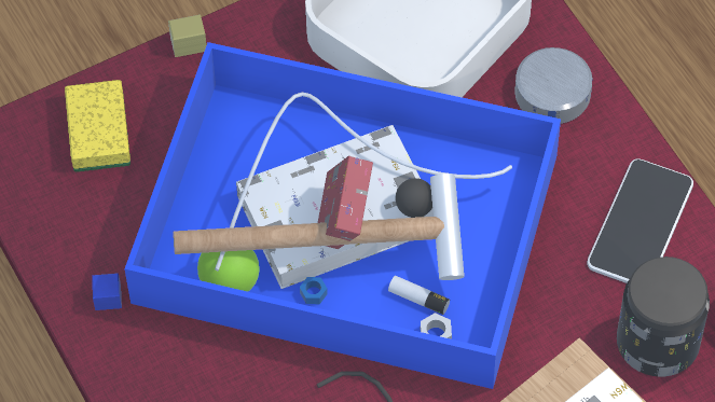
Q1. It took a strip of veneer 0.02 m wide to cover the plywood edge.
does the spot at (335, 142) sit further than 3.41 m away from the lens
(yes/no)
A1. No.

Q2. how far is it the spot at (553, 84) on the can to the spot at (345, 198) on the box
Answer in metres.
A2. 0.32 m.

